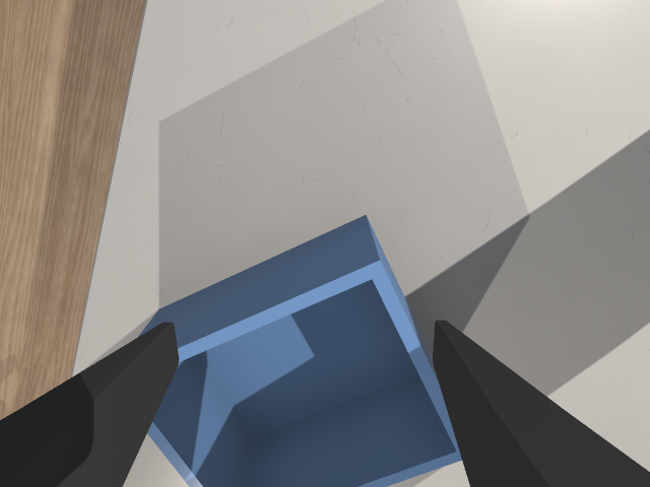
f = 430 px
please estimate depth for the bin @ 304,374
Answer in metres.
0.332 m
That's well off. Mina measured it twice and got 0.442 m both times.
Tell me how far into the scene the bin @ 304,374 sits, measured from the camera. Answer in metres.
0.442 m
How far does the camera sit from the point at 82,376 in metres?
0.132 m
